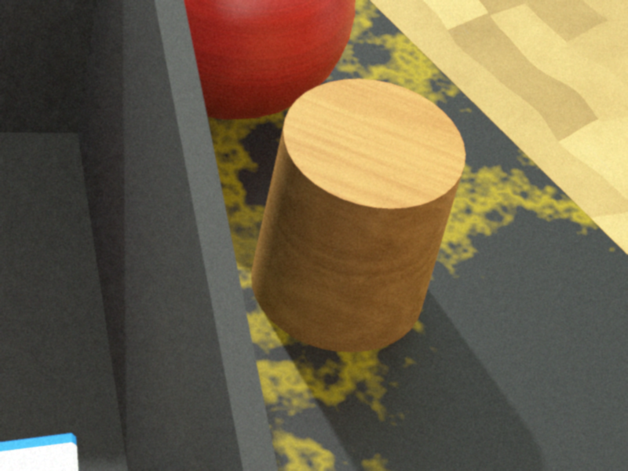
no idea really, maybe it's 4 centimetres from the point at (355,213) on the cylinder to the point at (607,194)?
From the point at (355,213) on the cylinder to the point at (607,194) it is 111 centimetres.
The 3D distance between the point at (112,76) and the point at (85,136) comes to 5 centimetres.
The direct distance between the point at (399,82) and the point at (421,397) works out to 13 centimetres.
